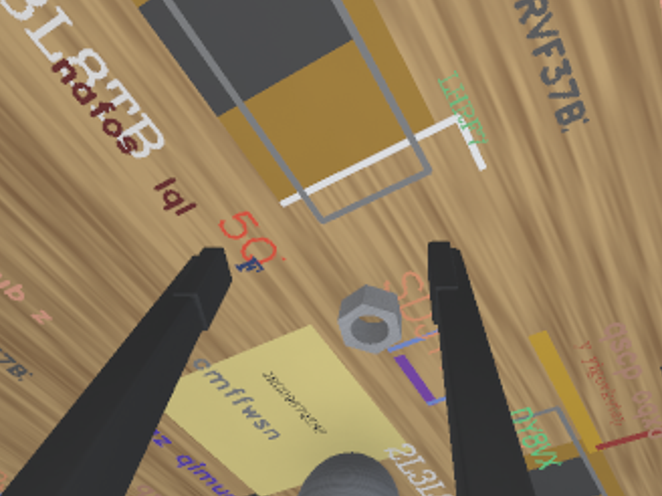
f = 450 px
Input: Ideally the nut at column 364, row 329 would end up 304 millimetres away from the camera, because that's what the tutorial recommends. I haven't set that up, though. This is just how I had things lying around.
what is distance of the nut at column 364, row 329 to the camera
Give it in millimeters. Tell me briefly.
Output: Roughly 210 millimeters from the viewpoint.
